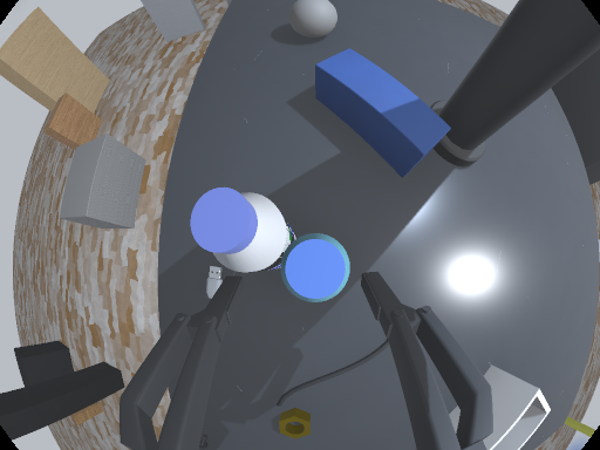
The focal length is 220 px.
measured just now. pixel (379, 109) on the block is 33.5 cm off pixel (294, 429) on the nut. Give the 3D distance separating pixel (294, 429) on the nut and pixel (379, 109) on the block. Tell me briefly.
Using the given value, 33.5 cm.
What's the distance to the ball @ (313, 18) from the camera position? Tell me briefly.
Depth: 21.5 cm.
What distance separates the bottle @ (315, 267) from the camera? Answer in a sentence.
It's 10.9 cm away.
